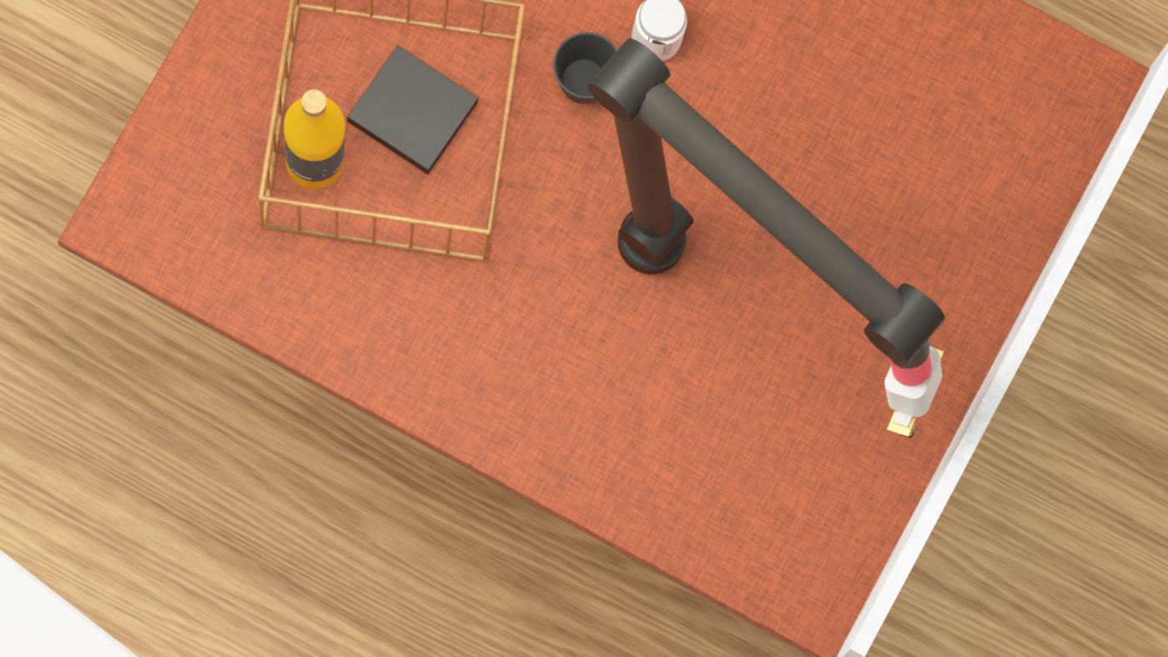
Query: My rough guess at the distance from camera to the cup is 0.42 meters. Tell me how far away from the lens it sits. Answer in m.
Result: 5.55
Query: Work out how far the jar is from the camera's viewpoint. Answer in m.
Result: 5.45
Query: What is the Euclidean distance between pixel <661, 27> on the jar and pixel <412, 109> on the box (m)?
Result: 0.34
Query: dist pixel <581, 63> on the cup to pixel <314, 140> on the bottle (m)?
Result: 0.43
